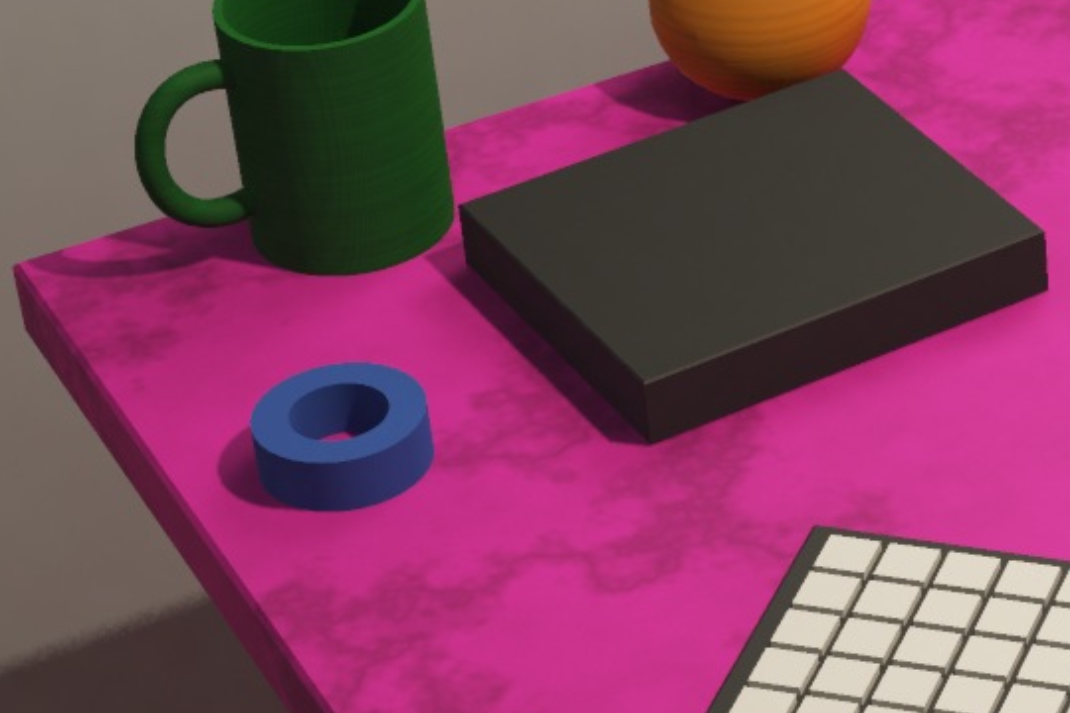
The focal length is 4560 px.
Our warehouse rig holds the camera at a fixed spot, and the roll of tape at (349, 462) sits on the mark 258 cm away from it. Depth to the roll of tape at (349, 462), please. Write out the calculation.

Distance ≈ 258.0 cm (from the question)
So the depth is 258.0 cm.
